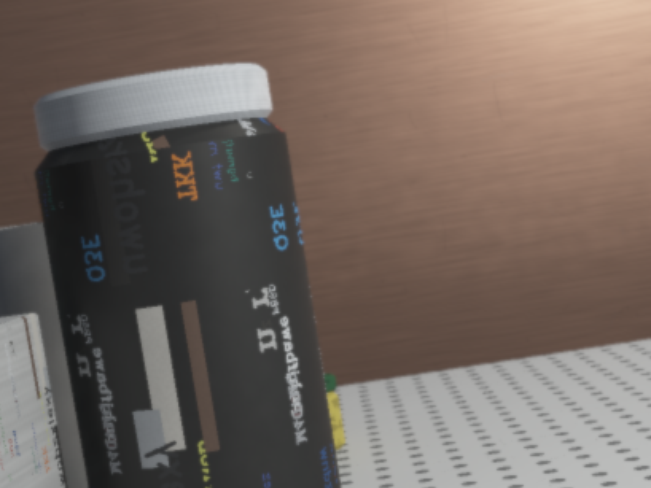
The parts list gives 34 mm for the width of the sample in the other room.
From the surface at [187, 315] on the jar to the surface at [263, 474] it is 48 mm.
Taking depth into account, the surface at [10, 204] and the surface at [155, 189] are 590 mm apart.
